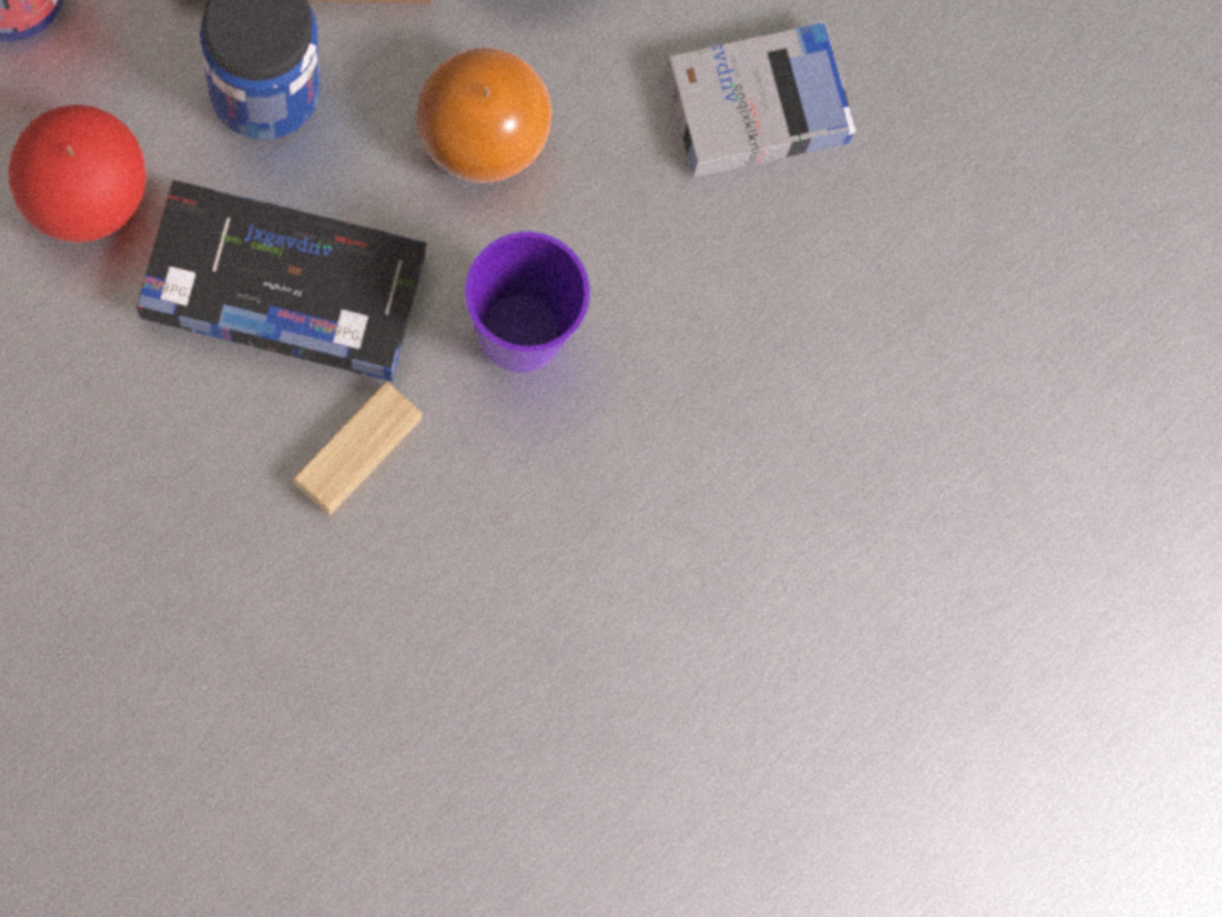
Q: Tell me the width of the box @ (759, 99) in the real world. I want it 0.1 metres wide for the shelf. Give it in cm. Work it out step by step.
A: Distance from the camera ~ 175.8 cm
Endpoints: (677, 117), (841, 81)
Apparent size = sqrt((841 - 677)**2 + (117 - 81)**2) = 168 px
Focal length ~ 3110 px
Actual size = distance from the camera * apparent size / focal length = 175.8 * 168 / 3110 = 9.5 cm
